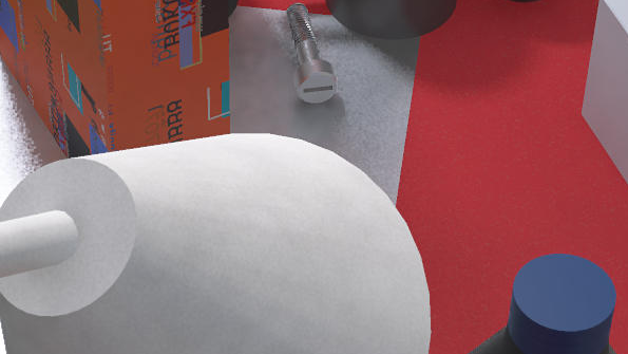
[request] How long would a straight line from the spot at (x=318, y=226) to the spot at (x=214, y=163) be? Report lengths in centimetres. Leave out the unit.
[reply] 3.1
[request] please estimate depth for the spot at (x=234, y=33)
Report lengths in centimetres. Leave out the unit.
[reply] 114.2
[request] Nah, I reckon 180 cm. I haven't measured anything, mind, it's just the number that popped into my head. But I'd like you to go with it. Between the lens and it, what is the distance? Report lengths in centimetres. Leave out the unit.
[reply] 114.2
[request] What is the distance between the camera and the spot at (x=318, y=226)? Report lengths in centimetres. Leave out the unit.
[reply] 53
